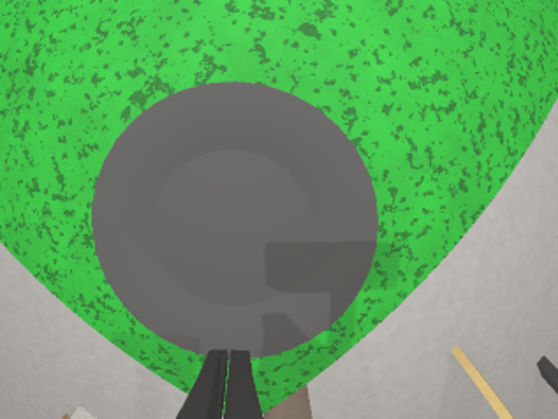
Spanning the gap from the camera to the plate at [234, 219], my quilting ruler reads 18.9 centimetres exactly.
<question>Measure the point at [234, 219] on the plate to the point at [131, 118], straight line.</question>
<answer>9.4 centimetres</answer>
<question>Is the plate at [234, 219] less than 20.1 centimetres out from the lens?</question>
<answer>Yes</answer>
